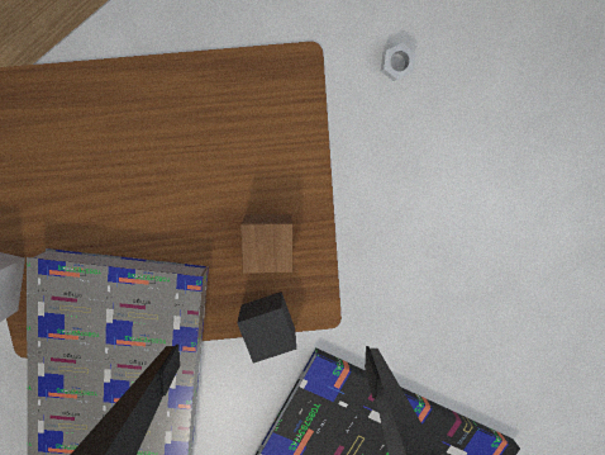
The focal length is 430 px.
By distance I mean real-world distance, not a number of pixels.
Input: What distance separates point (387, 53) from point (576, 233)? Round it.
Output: From point (387, 53) to point (576, 233) it is 25 centimeters.
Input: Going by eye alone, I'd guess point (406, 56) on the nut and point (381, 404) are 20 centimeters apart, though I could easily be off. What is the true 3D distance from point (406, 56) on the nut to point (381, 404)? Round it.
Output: Measured point to point, point (406, 56) on the nut and point (381, 404) are 32 centimeters apart.
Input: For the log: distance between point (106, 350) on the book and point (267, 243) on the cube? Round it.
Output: The vector from point (106, 350) on the book to point (267, 243) on the cube has a length of 18 centimeters.
